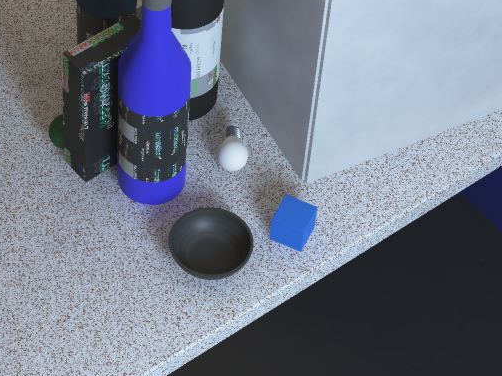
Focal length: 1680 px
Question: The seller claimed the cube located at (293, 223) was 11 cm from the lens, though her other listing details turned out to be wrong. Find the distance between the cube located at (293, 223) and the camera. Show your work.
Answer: Real size ≈ 4.3 cm
Opposite edges: (274, 215), (311, 230)
Apparent size = sqrt((311 - 274)^2 + (230 - 215)^2) = 40 px
Distance = focal length * real size / apparent size = 1680 * 4.3 / 40 = 180.6 cm
